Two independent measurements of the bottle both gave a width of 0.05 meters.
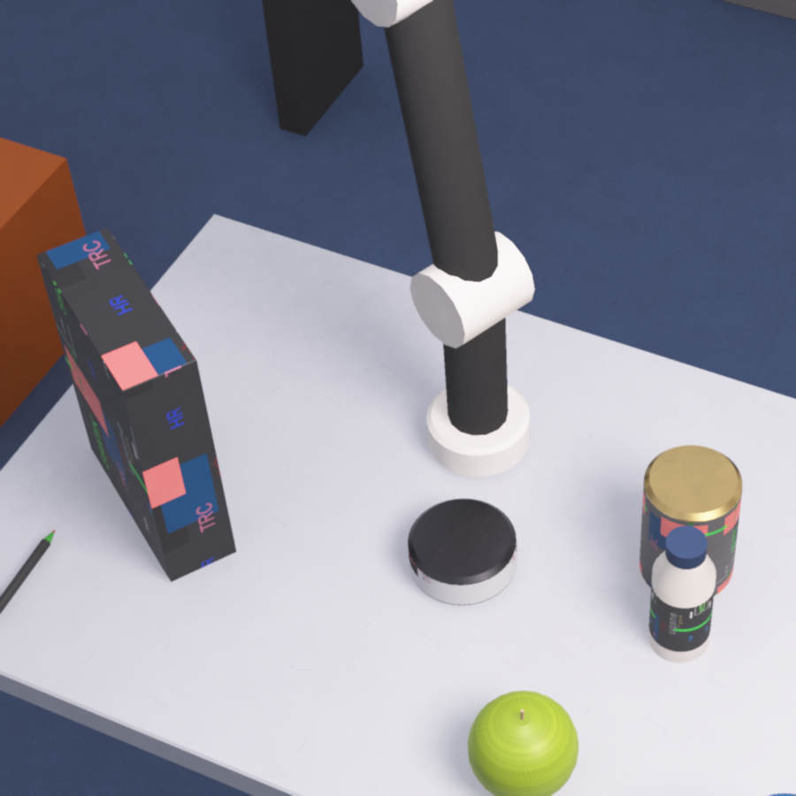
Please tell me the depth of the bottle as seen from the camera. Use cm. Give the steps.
Physical span: about 5.0 cm, as given
Opposite edges: (651, 591), (713, 596)
Span in pixels = sqrt((713 - 651)^2 + (596 - 591)^2) = 62 px
Focal length: about 1890 px
Distance from the camera = focal length * physical span / span in pixels = 1890 * 5.0 / 62 = 152.4 cm
